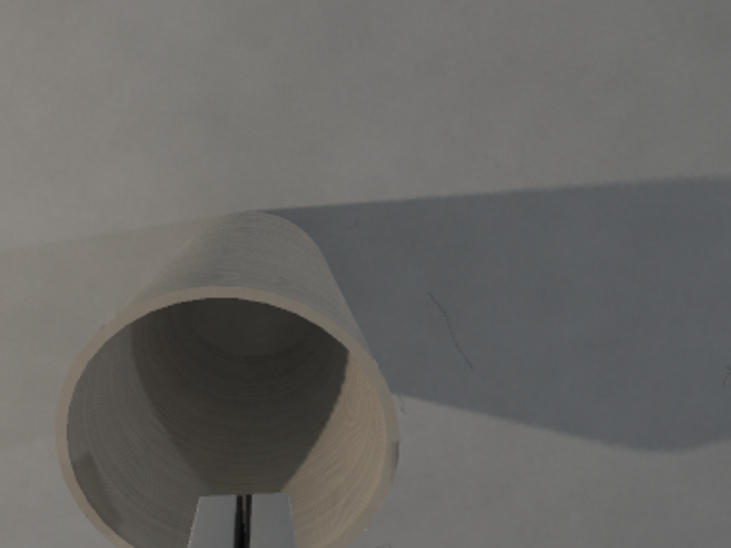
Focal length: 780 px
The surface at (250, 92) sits 27.2 centimetres from the camera.
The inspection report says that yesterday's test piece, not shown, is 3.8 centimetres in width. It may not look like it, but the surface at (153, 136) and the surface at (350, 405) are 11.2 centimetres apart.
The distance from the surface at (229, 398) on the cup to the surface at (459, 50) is 13.5 centimetres.
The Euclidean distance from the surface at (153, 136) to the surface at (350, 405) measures 11.2 centimetres.
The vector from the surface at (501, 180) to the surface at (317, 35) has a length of 7.8 centimetres.
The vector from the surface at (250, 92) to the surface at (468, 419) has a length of 14.5 centimetres.
